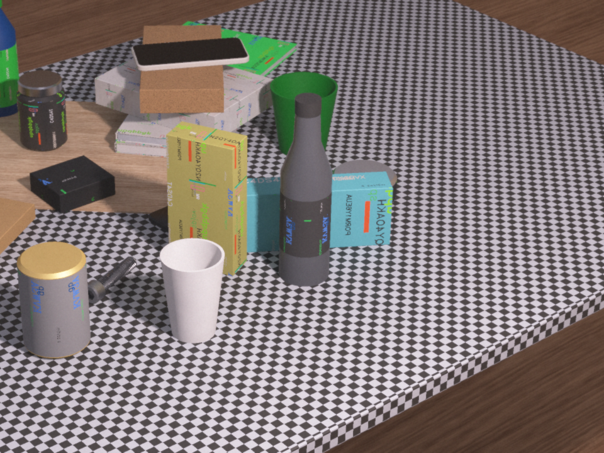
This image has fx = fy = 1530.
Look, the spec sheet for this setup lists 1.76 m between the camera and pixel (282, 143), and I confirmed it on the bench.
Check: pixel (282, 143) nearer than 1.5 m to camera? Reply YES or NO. NO
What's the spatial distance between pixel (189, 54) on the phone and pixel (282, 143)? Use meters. 0.15
